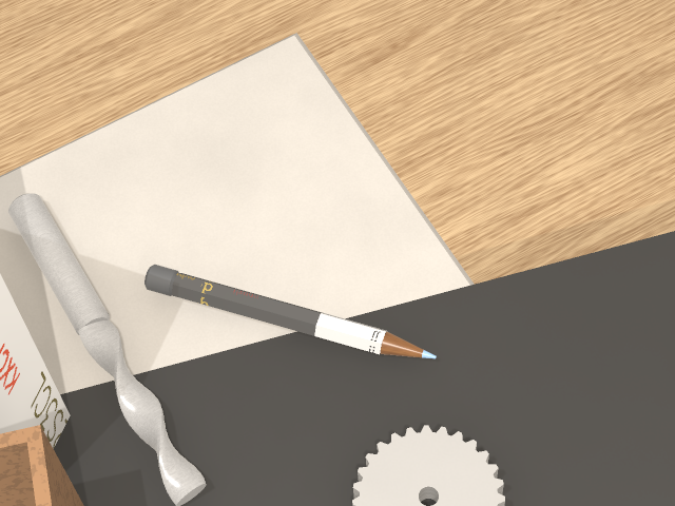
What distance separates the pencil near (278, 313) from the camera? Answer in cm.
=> 52.1 cm.
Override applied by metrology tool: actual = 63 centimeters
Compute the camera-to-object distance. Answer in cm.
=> 63 cm.
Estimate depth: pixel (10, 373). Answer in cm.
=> 55.3 cm.
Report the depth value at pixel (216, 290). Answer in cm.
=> 63.6 cm.
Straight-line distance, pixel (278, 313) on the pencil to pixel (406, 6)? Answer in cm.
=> 142.1 cm.
